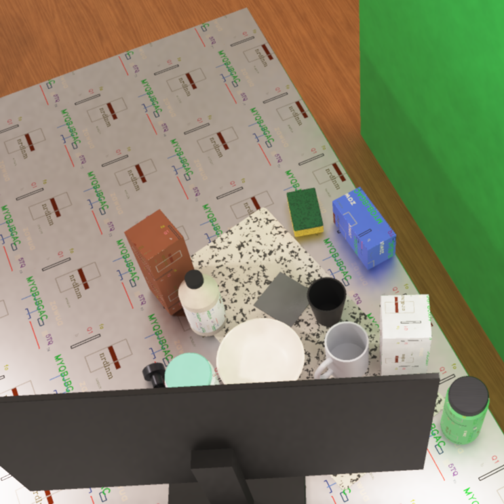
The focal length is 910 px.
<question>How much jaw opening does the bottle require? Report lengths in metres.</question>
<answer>0.06 metres.</answer>
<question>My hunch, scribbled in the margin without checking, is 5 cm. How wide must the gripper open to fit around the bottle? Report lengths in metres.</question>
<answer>0.06 metres.</answer>
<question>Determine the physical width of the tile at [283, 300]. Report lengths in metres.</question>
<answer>0.08 metres.</answer>
